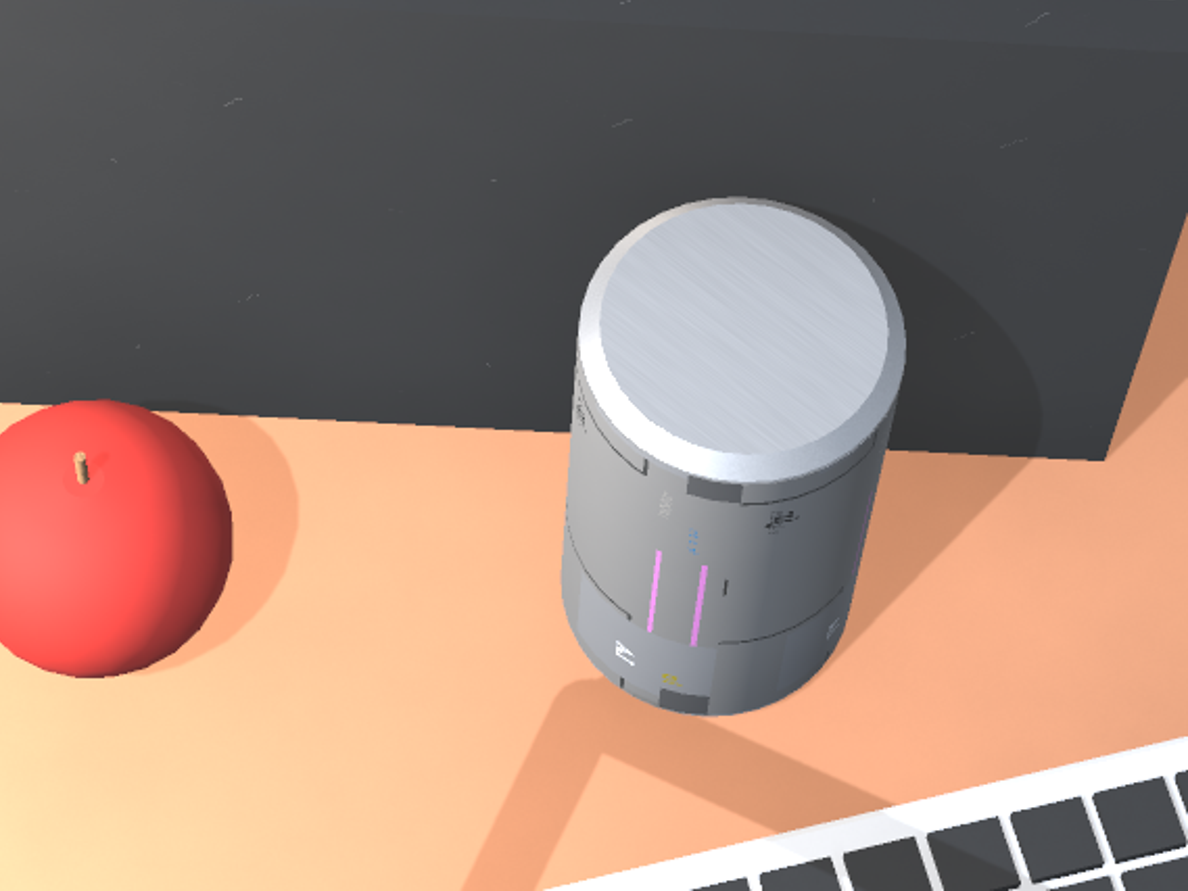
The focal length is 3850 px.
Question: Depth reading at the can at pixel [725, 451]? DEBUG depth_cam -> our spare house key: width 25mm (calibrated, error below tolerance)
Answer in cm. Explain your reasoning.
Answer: Actual size ≈ 6.4 cm
Edge pixels: (570, 439), (879, 474)
Apparent size = √((879 − 570)² + (474 − 439)²) = 311 px
Distance = focal length × actual size / apparent size = 3850 × 6.4 / 311 = 79.2 cm
